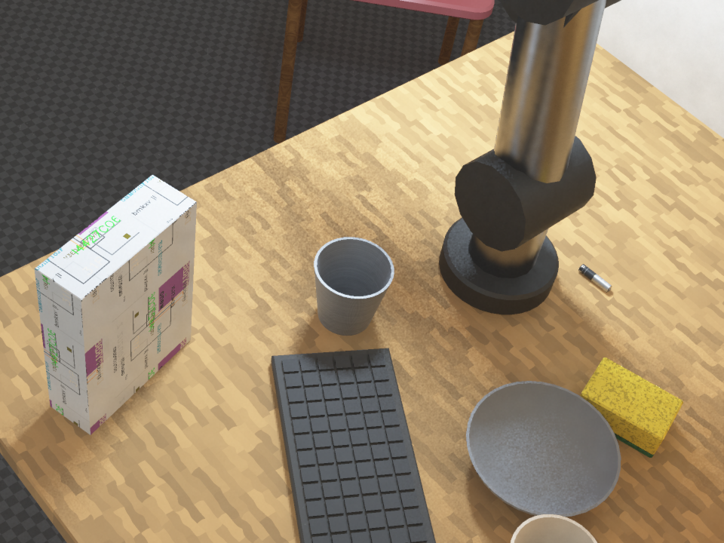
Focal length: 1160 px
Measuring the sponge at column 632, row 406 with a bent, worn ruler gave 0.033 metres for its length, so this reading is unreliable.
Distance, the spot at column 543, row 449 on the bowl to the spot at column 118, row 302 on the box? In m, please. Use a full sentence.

The direct distance between the spot at column 543, row 449 on the bowl and the spot at column 118, row 302 on the box works out to 0.474 metres.

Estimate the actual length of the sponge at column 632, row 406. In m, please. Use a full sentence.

Along its longest axis, the sponge at column 632, row 406 measures 0.096 metres.

